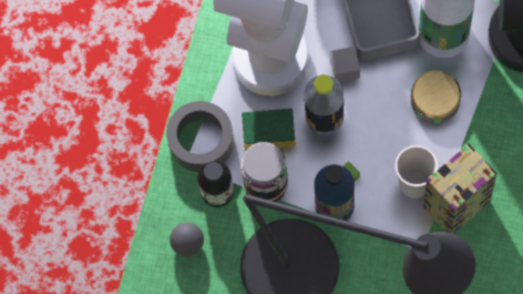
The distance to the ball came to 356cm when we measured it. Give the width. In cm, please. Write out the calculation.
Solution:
Depth = 356.0 cm (your figure)
Edges: (174, 251), (198, 228)
Span in pixels = sqrt((198 - 174)^2 + (251 - 228)^2) = 33 px
Focal length: about 2110 px
Physical span = depth * span in pixels / focal length = 356.0 * 33 / 2110 = 5.6 cm
